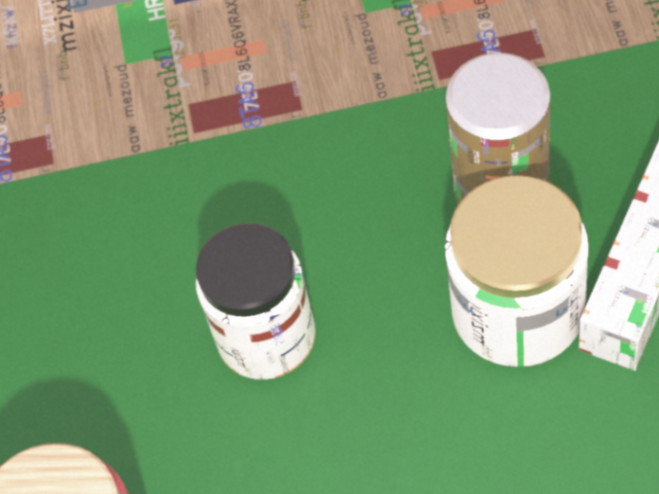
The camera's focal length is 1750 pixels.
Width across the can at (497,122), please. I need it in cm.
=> 6.3 centimeters
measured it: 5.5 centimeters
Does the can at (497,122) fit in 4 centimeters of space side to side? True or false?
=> False
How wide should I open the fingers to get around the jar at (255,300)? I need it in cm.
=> 5.5 centimeters
